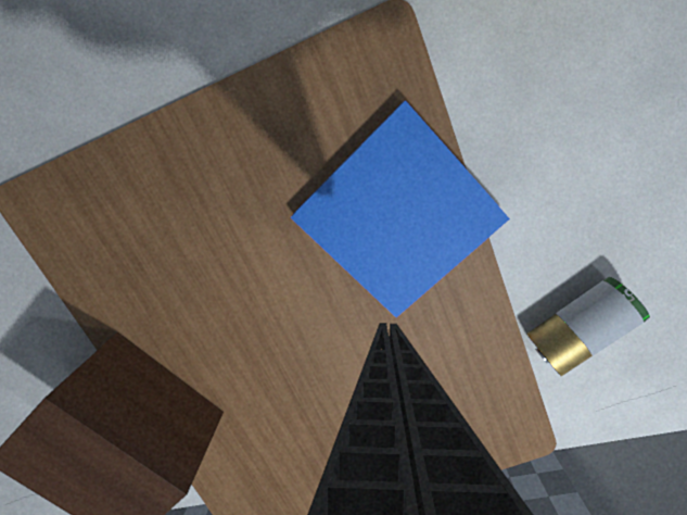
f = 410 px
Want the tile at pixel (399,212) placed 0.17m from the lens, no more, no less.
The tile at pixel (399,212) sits 0.19m from the camera.
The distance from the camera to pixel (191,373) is 0.231m.
